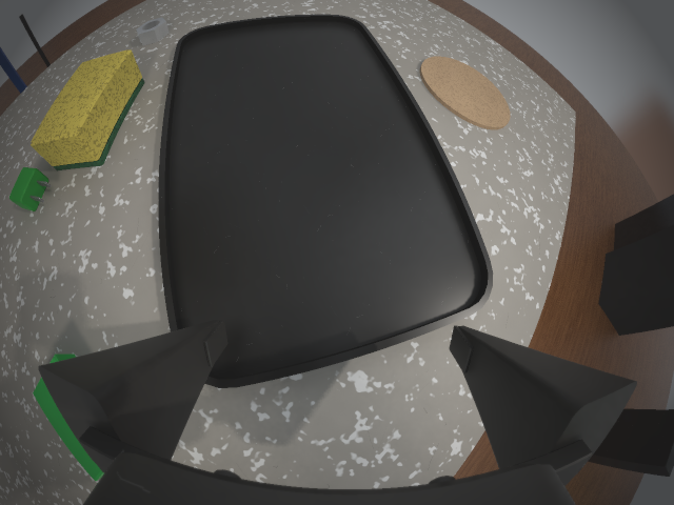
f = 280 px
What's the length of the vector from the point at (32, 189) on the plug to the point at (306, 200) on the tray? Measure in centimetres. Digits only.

21.8

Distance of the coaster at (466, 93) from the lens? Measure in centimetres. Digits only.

21.7

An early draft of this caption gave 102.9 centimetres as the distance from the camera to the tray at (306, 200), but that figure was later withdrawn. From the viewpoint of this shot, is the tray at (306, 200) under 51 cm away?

yes

